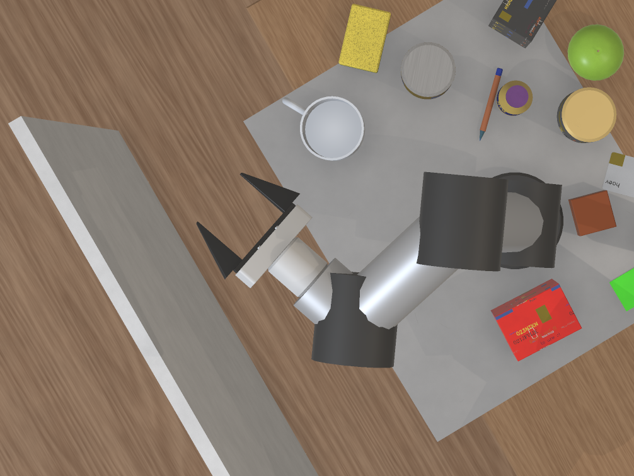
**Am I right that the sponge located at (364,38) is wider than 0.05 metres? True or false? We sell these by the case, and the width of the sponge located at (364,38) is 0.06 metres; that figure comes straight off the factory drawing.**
true

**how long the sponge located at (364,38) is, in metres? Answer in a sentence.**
It's 0.09 metres long.

